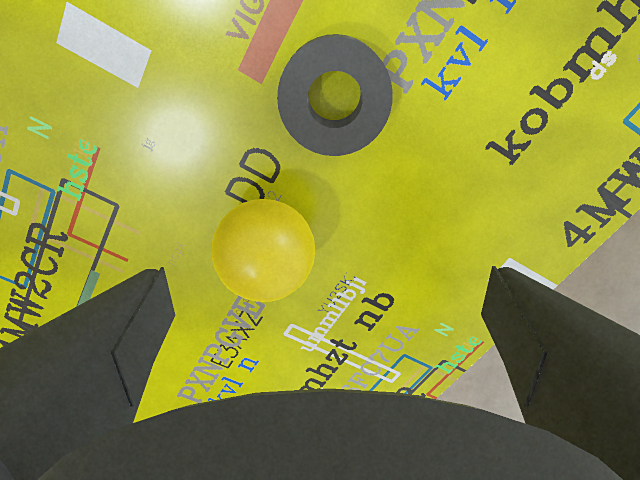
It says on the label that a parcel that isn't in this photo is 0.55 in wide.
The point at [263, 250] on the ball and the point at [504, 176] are 7 in apart.
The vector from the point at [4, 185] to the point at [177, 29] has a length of 7 in.
